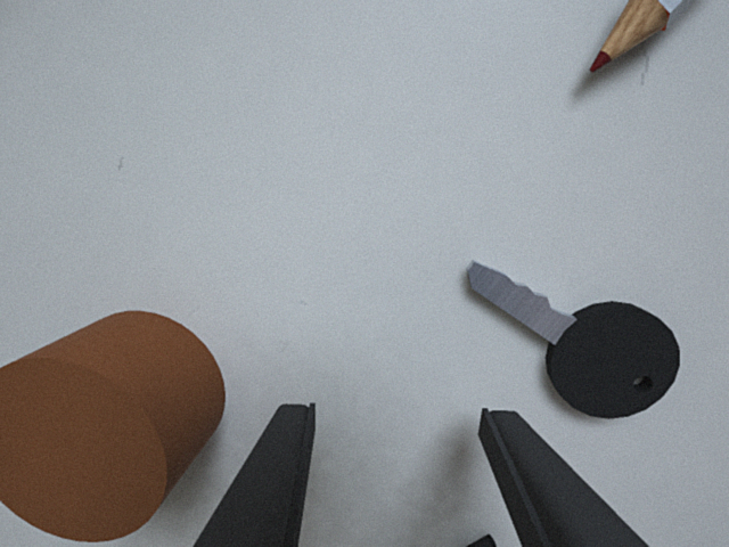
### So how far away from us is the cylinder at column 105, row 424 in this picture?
8 cm

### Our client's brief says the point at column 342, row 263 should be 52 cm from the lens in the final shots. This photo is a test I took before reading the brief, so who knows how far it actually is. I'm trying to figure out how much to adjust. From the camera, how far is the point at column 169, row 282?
10 cm

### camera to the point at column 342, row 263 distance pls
9 cm

